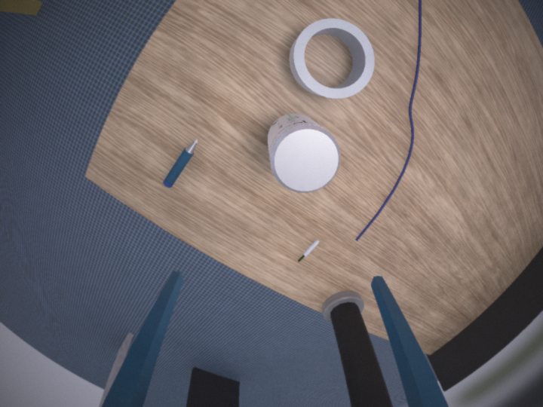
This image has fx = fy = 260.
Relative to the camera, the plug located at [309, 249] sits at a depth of 17.1 inches.
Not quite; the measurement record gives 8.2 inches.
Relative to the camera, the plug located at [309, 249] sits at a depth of 8.2 inches.
